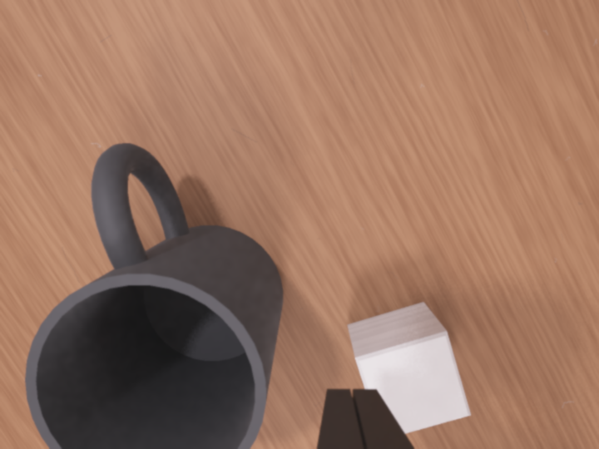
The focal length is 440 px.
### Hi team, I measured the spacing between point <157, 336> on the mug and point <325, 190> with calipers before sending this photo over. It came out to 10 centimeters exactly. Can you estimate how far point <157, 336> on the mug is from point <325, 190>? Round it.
10 centimeters.

